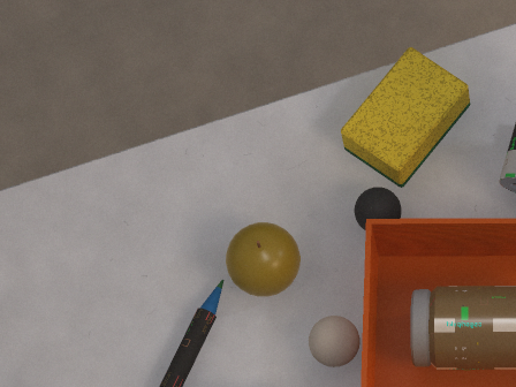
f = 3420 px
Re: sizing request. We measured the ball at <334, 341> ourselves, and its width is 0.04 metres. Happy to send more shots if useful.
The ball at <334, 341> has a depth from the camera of 2.7 metres.
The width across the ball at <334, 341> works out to 0.04 metres.
